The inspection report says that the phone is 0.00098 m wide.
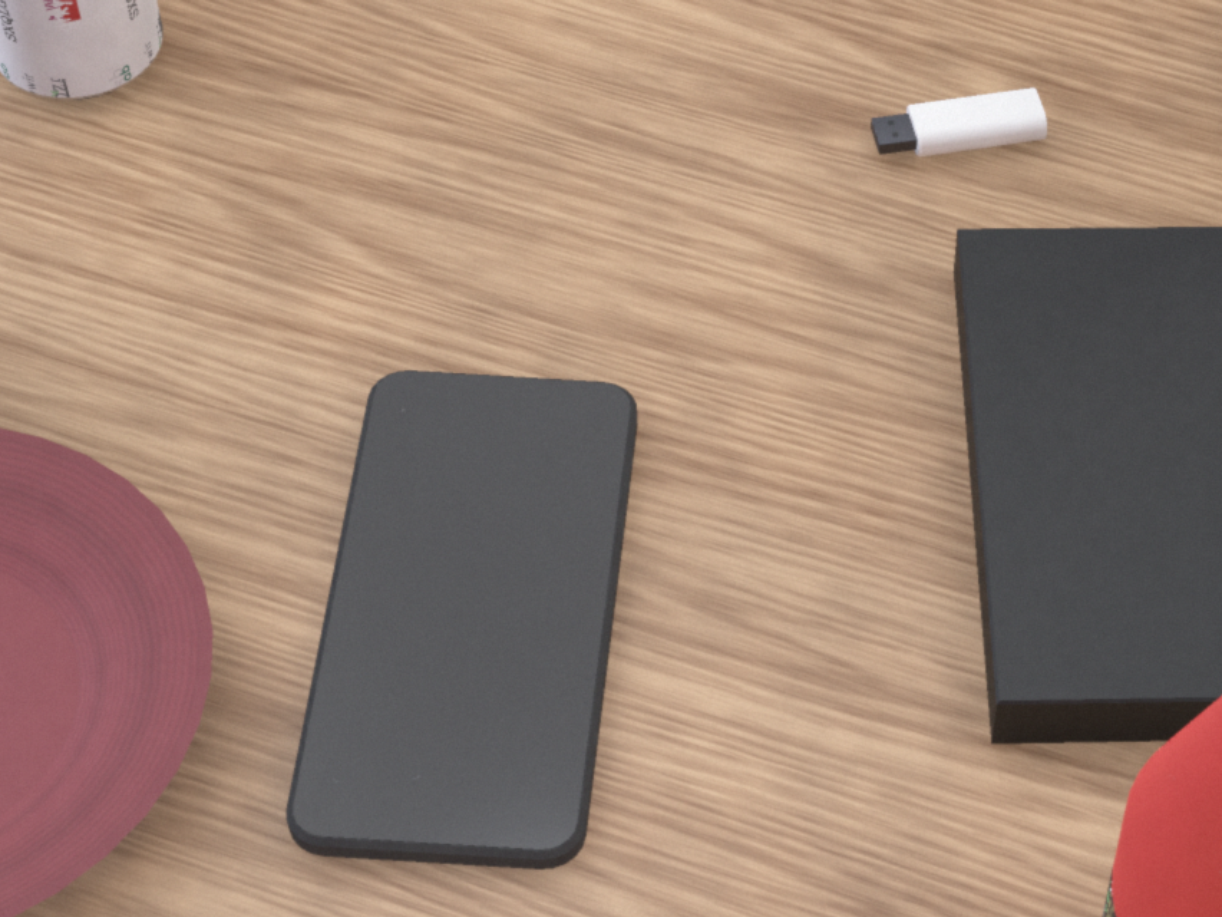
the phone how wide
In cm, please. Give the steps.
0.00098 m can't be right, so I'll go by the picture.
Depth ≈ 75.4 cm
Edge pixels: (327, 602), (610, 637)
Size in the image = √((610 − 327)² + (637 − 602)²) = 285 px
Focal length ≈ 2800 px
Actual size = depth × size in the image / focal length = 75.4 × 285 / 2800 = 7.7 cm
